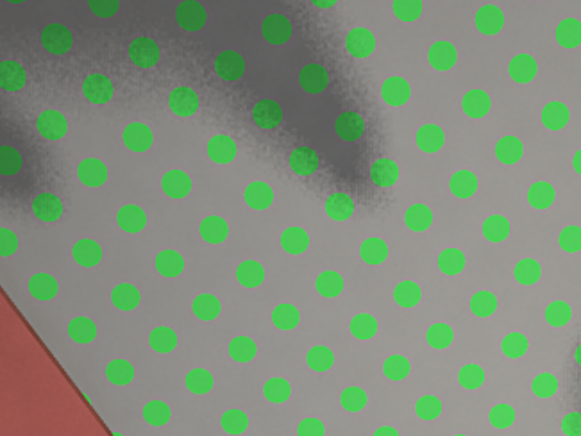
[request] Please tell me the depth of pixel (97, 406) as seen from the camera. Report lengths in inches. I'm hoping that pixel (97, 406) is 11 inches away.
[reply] The depth of pixel (97, 406) is 8 inches.
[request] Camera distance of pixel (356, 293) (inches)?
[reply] Seen from the camera, pixel (356, 293) lies at a depth of 7.2 inches.
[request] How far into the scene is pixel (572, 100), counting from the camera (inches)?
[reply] Measured from the camera, pixel (572, 100) is 6.4 inches away.
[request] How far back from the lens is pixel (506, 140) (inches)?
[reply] The z-distance from the camera to pixel (506, 140) is 6.6 inches.
